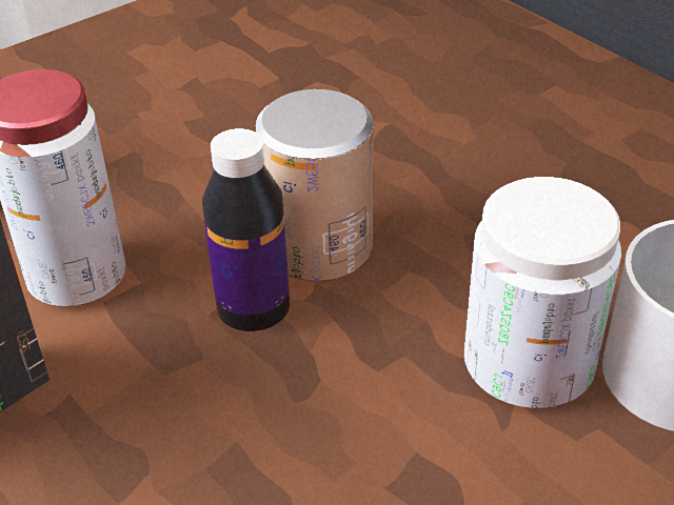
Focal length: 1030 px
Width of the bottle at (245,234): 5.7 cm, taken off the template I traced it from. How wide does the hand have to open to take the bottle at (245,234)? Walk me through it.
Physical size = 5.7 cm (as stated)
No estimate is needed, so the answer is 5.7 cm.
